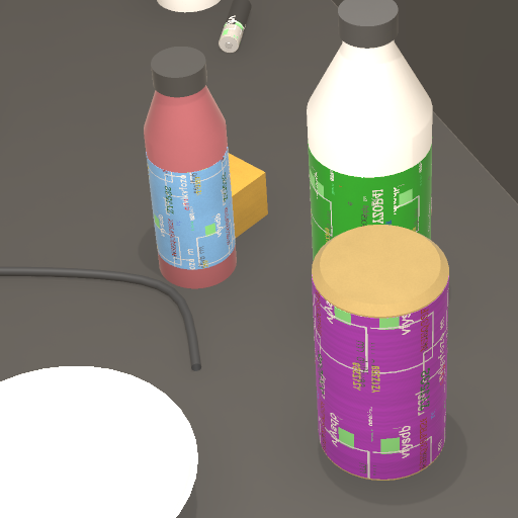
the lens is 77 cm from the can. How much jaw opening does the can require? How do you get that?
Depth = 77.0 cm (your figure)
Edges: (315, 352), (446, 352)
Span in pixels = 446 − 315 = 131 px
Focal length ≈ 1710 px
Real span = depth × span in pixels ÷ focal length = 77.0 × 131 ÷ 1710 = 5.9 cm
